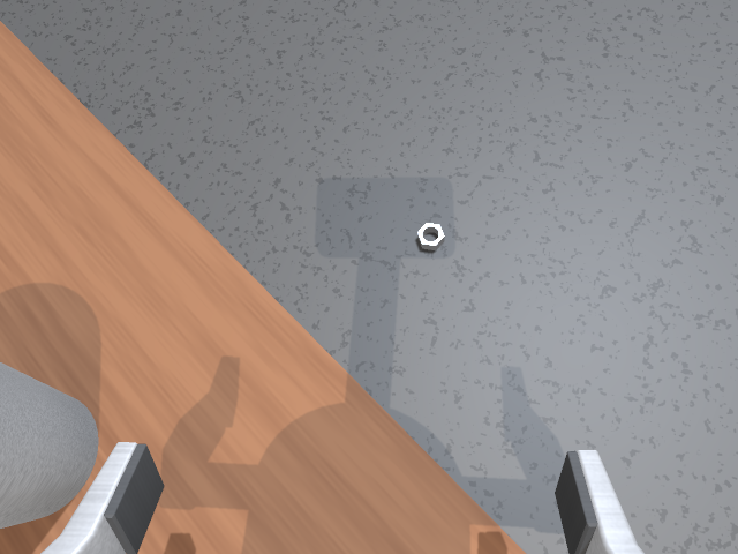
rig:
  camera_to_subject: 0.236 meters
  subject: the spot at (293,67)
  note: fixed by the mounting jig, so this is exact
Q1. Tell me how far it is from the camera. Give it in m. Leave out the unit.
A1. 0.236

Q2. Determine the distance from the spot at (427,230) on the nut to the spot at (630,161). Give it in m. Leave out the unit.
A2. 0.08

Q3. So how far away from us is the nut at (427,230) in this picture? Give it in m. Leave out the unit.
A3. 0.196

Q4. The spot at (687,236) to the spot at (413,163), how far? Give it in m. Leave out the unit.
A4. 0.102

